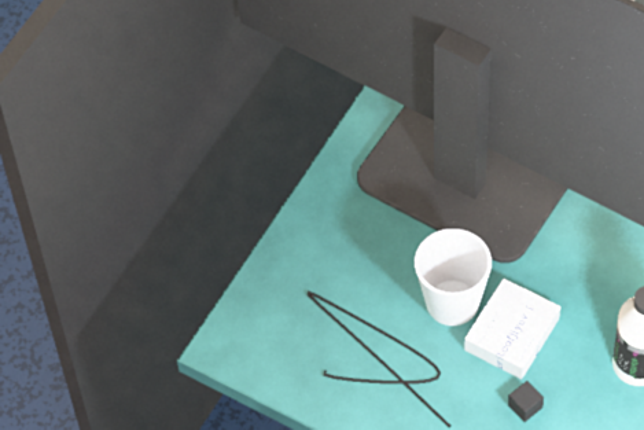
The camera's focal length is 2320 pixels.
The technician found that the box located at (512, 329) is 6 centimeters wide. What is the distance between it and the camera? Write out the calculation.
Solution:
Physical span = 6.0 cm (from the question)
Opposite edges: (483, 310), (540, 345)
Span in pixels = sqrt((540 - 483)^2 + (345 - 310)^2) = 67 px
Distance from the camera = focal length * physical span / span in pixels = 2320 * 6.0 / 67 = 207.8 cm
